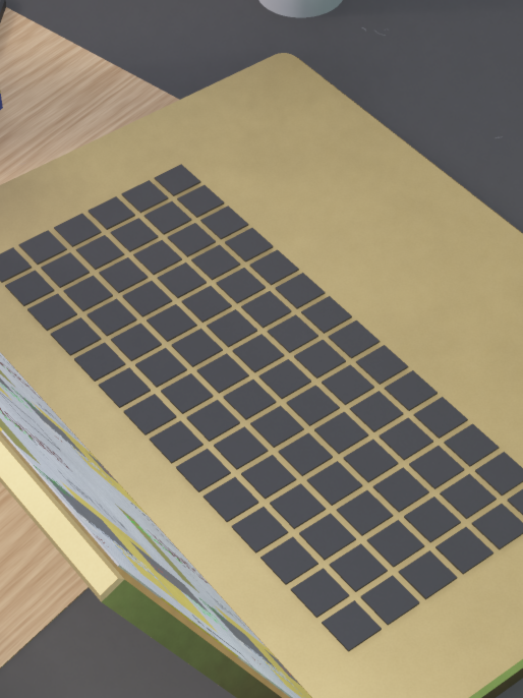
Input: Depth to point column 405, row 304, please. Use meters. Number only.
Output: 0.758
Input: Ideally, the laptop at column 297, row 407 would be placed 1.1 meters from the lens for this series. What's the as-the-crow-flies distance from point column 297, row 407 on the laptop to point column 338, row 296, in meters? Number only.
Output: 0.069
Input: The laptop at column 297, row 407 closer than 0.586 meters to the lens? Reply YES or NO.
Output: NO
